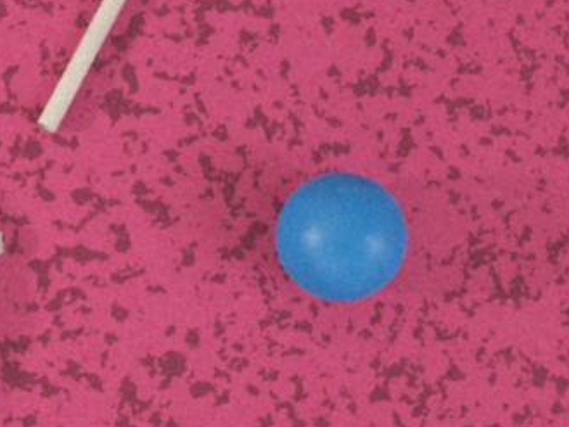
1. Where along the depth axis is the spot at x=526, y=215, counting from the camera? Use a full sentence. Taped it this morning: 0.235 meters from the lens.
The camera sees the spot at x=526, y=215 at a depth of 0.235 meters.
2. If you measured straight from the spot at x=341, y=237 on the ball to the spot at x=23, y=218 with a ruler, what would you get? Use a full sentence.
The Euclidean distance from the spot at x=341, y=237 on the ball to the spot at x=23, y=218 measures 0.072 meters.
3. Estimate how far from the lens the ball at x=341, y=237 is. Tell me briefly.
The ball at x=341, y=237 is at a depth of 0.188 meters.
